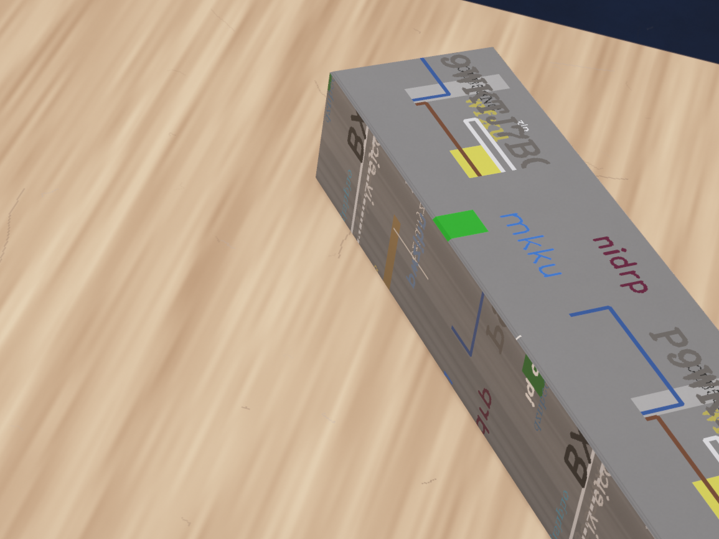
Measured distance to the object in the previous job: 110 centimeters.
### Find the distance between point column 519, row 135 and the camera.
57.2 centimeters

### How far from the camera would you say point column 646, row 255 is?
54 centimeters

